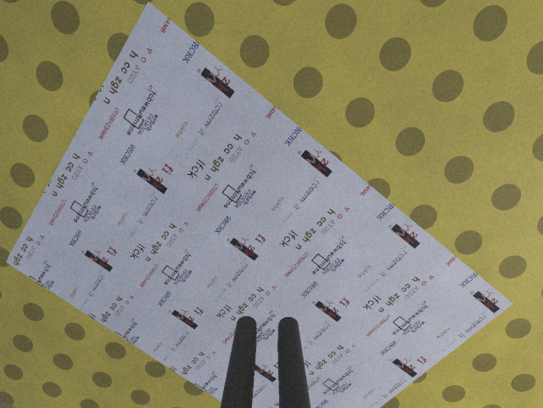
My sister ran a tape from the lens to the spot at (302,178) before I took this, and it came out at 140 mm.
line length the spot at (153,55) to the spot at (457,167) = 141 mm.
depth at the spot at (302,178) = 140 mm.
